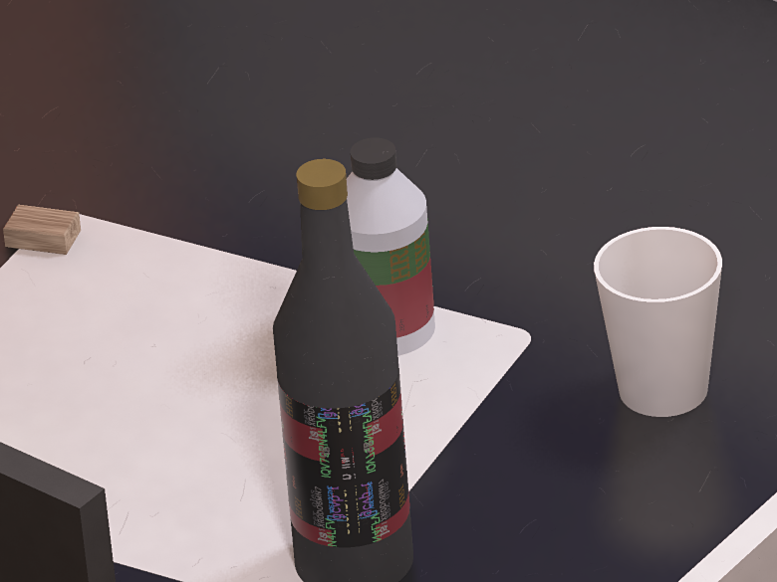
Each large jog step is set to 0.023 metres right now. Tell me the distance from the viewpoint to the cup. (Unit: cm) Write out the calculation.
Real size ~ 12.4 cm
Edge pixels: (657, 227), (657, 416)
Size in the image = 416 - 227 = 189 px
Focal length ~ 5600 px
Depth = focal length * real size / size in the image = 5600 * 12.4 / 189 = 367.4 cm
